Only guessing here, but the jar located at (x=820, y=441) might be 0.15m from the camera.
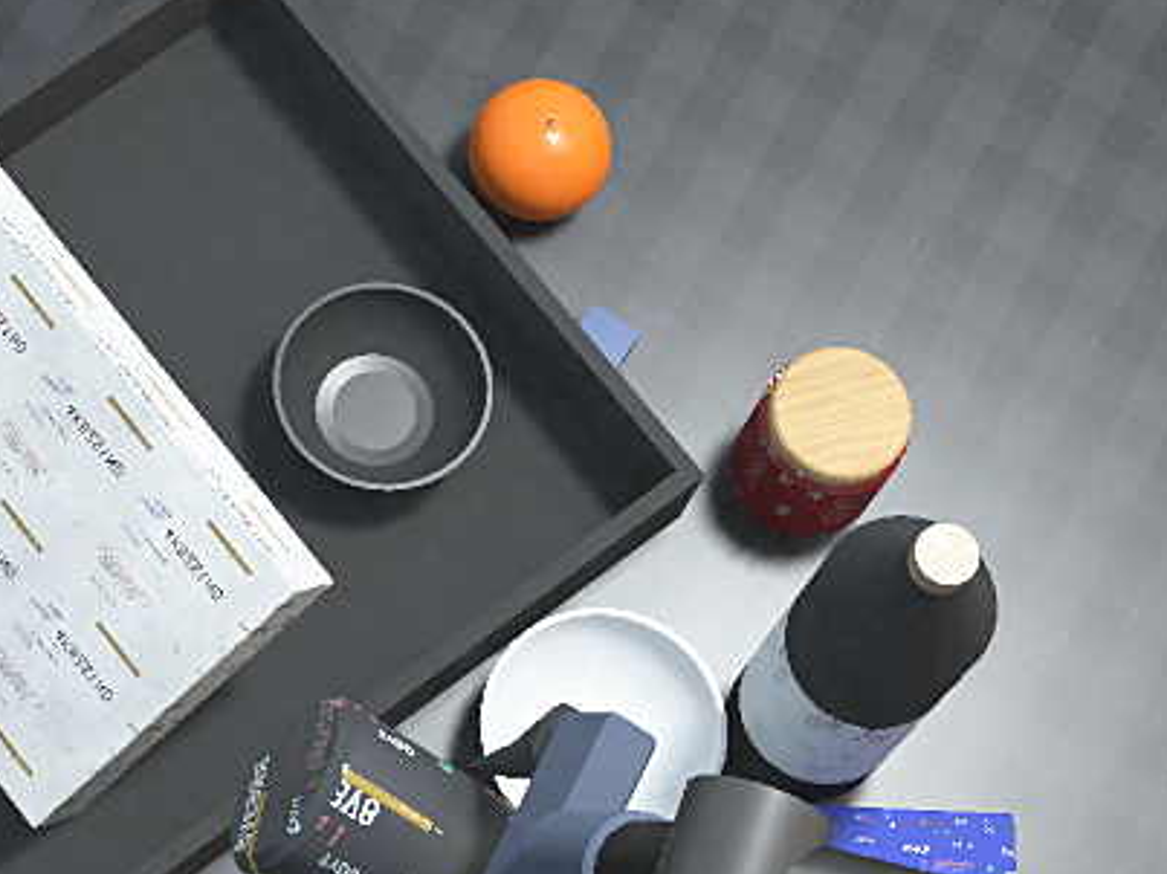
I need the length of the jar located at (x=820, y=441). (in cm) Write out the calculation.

Depth ≈ 214.9 cm
Endpoints: (767, 524), (876, 360)
Size in pixels = √((876 - 767)² + (524 - 360)²) = 197 px
Focal length ≈ 4000 px
Real size = depth × size in pixels / focal length = 214.9 × 197 / 4000 = 10.6 cm
